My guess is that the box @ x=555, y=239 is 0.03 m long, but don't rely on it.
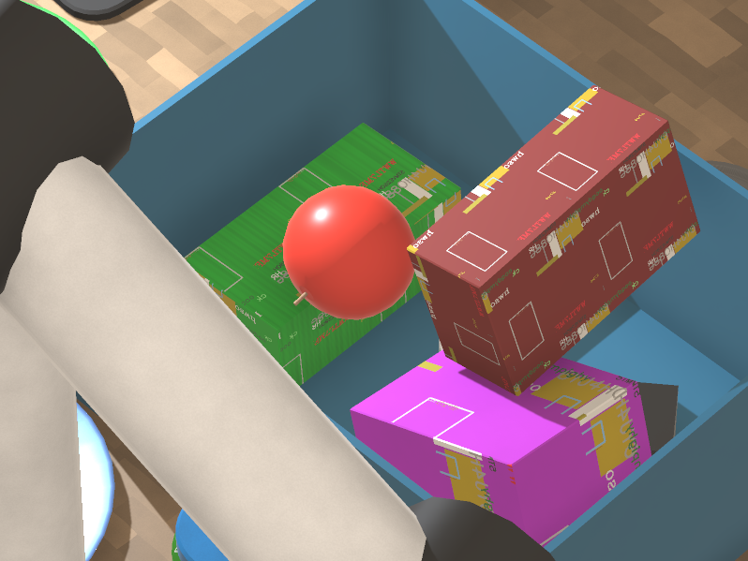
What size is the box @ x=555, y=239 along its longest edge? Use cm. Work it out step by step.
Depth ≈ 252.9 cm
Opposite edges: (441, 341), (671, 132)
Apparent span = sqrt((671 - 441)^2 + (341 - 132)^2) = 311 px
Focal length ≈ 4320 px
Actual span = depth * apparent span / focal length = 252.9 * 311 / 4320 = 18.2 cm
